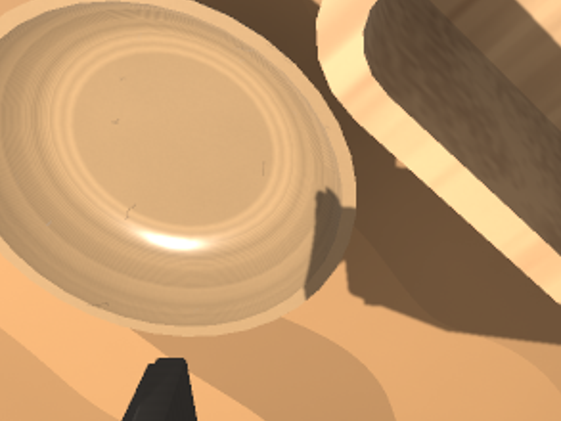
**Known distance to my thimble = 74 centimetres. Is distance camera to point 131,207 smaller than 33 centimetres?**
Yes

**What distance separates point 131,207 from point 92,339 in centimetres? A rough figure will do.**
5 centimetres

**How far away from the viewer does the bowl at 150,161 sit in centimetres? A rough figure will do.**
24 centimetres

